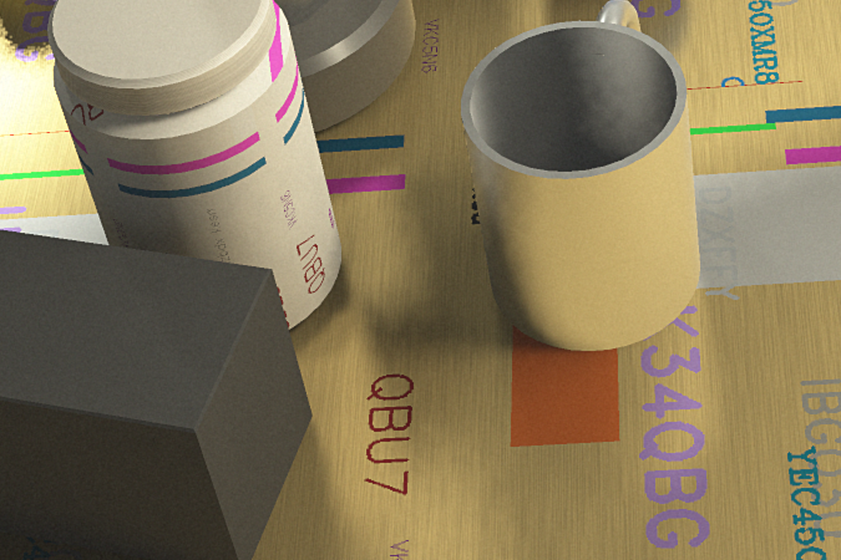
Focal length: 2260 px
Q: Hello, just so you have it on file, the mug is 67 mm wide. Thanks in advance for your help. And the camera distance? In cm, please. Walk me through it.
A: True size ≈ 6.7 cm (from the question)
Edges: (476, 197), (690, 160)
Size in pixels = √((690 − 476)² + (197 − 160)²) = 217 px
Depth = focal length × true size / size in pixels = 2260 × 6.7 / 217 = 69.8 cm
